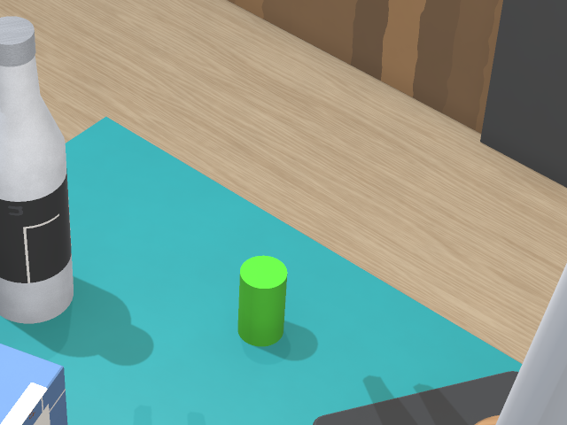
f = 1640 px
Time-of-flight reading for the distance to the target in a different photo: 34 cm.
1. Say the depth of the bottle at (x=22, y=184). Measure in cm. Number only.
106.3
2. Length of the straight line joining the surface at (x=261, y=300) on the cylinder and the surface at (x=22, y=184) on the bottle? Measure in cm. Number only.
18
